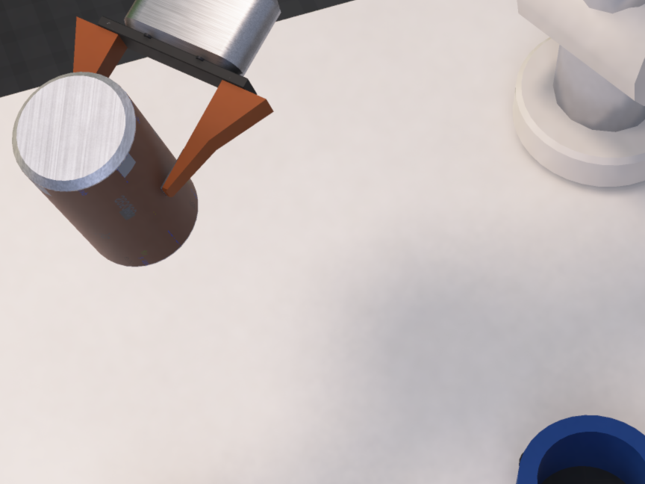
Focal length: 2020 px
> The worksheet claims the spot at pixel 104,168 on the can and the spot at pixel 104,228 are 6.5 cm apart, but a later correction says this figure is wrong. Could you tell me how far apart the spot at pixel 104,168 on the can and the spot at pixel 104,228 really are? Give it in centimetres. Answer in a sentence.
The Euclidean distance from the spot at pixel 104,168 on the can to the spot at pixel 104,228 measures 6.1 cm.
